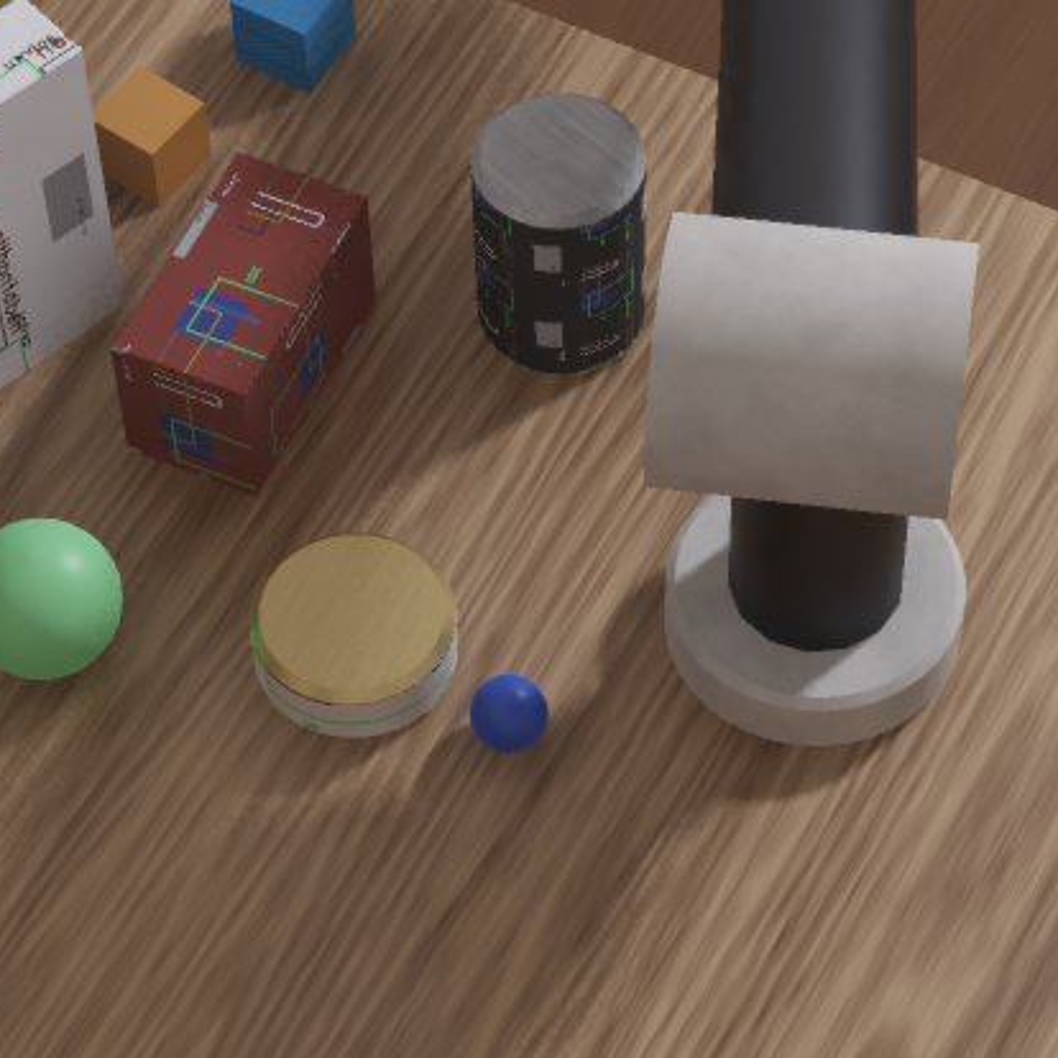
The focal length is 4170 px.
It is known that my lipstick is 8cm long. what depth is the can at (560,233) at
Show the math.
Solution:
Actual size: about 7.3 cm
Edge pixels: (474, 233), (645, 233)
Apparent size = 645 - 474 = 171 px
Distance from the camera = focal length * actual size / apparent size = 4170 * 7.3 / 171 = 178.0 cm
